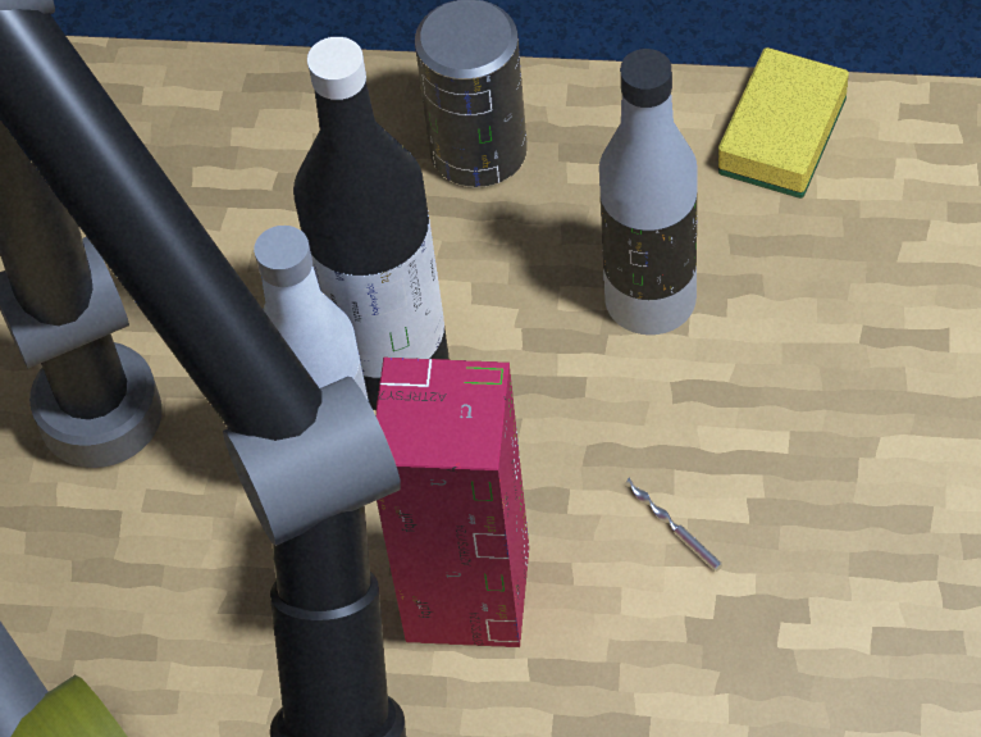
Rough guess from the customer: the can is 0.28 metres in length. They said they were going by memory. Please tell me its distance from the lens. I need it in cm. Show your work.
Actual size ≈ 12.9 cm
Edge pixels: (463, 0), (479, 186)
Size in the image = √((479 - 463)² + (186 - 0)²) = 187 px
Focal length ≈ 2510 px
Distance = focal length × actual size / size in the image = 2510 × 12.9 / 187 = 173.1 cm
